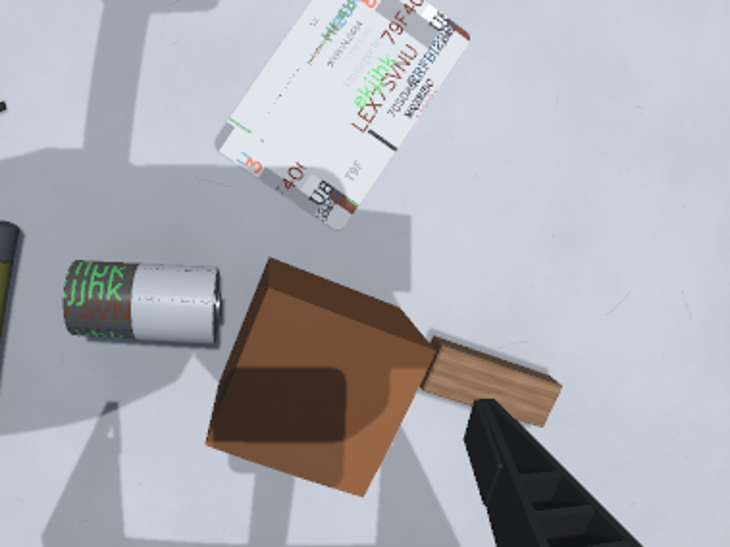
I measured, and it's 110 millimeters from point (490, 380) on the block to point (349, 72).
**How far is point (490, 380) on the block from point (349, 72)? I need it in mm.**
110

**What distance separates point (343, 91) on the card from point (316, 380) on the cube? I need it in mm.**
91

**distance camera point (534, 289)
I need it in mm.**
211

